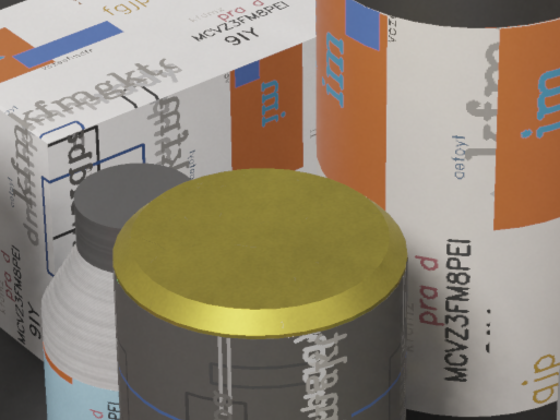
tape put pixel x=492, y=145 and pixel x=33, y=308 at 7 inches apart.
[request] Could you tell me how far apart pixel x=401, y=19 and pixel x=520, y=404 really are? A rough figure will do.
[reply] 4 inches.
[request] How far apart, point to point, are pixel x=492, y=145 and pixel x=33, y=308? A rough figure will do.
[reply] 7 inches.
